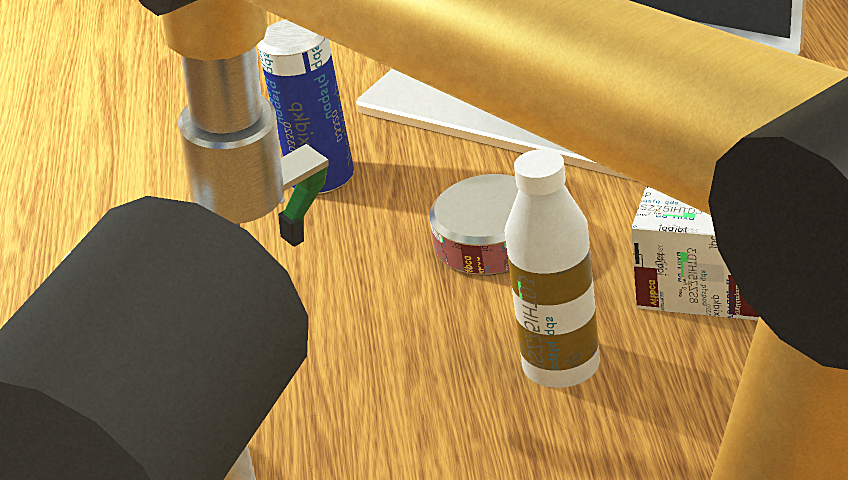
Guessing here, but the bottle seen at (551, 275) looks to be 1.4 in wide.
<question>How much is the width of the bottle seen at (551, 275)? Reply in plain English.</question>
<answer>It's about 2 in across.</answer>
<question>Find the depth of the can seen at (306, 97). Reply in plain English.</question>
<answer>Around 45.7 in.</answer>
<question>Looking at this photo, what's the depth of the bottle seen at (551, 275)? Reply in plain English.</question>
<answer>Depth: 37.3 in.</answer>
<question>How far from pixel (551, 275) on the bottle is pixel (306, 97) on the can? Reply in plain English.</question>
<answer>That's roughly 11.8 in.</answer>
